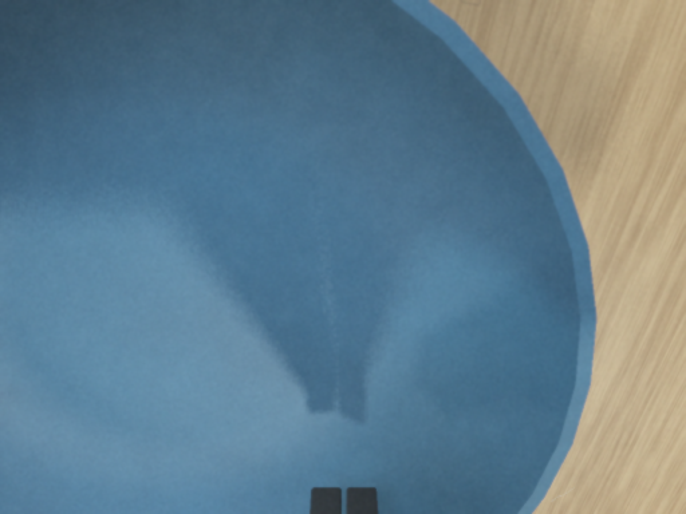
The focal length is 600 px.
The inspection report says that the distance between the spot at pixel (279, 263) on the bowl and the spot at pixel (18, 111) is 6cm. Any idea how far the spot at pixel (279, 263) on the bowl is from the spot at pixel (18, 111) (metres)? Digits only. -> 0.06
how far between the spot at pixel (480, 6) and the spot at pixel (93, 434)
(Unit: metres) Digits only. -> 0.137
